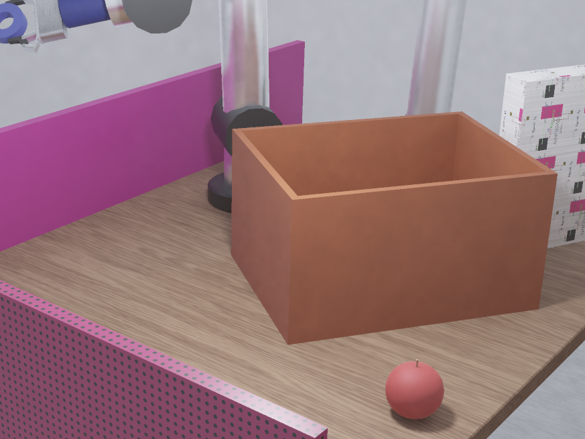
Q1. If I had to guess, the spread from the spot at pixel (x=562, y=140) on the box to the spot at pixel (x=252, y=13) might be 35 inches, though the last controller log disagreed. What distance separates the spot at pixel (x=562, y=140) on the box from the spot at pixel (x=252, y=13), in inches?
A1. 22

